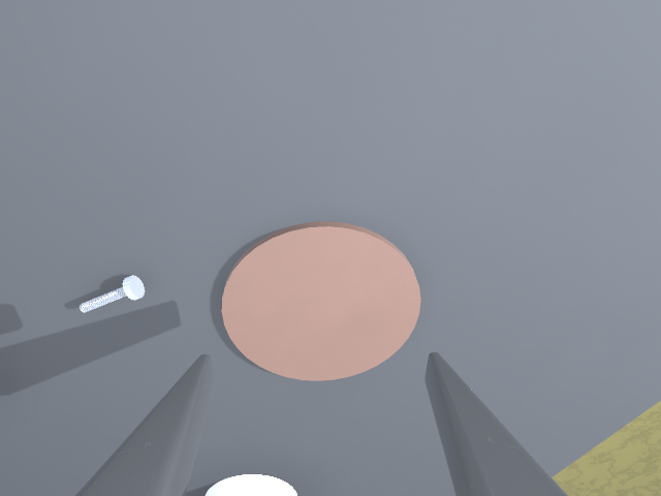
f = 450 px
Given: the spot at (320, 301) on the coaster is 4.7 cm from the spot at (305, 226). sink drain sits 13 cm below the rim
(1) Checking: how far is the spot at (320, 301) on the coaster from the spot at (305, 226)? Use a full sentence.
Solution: The 3D distance between the spot at (320, 301) on the coaster and the spot at (305, 226) comes to 4.7 cm.
